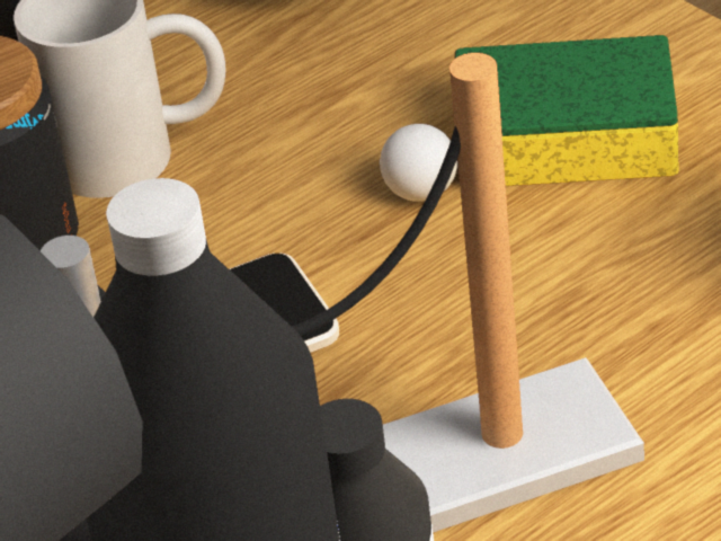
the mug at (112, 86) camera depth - 1253 millimeters
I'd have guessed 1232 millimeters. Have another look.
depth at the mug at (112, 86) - 1253 millimeters
